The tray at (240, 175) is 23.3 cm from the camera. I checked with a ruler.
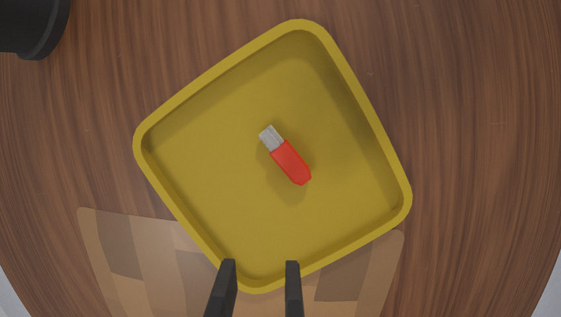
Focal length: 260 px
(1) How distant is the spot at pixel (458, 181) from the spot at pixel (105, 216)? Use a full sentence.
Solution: Taking depth into account, the spot at pixel (105, 216) and the spot at pixel (458, 181) are 40.3 cm apart.
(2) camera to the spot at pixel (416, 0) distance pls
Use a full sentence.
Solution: The camera is separated from the spot at pixel (416, 0) by 19.5 cm.
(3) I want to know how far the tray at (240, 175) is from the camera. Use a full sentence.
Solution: Seen from the camera, the tray at (240, 175) lies at a depth of 23.3 cm.
